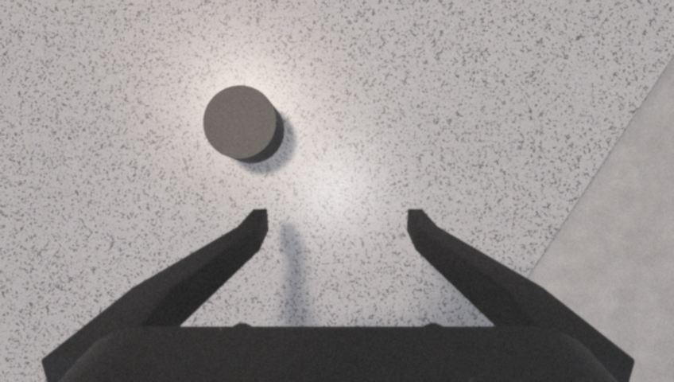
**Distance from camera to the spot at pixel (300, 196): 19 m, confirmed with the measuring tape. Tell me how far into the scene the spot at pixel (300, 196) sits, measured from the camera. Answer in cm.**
It looks closer to 19.2cm, so I'd double-check that 19 m.

